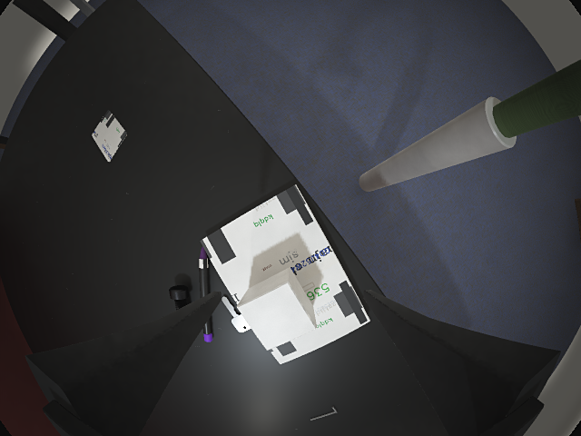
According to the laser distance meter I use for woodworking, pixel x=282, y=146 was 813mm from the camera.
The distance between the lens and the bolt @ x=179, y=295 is 184mm.
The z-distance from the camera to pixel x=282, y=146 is 813mm.
